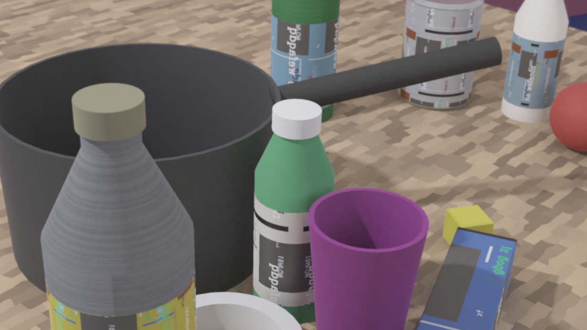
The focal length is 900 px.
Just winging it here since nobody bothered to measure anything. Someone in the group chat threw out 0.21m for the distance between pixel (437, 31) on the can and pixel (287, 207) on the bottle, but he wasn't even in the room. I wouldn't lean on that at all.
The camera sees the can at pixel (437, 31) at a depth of 0.852m.
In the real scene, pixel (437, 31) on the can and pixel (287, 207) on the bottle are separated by 0.366m, point to point.
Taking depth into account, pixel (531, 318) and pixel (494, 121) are 0.309m apart.
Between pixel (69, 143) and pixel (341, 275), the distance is 0.311m.
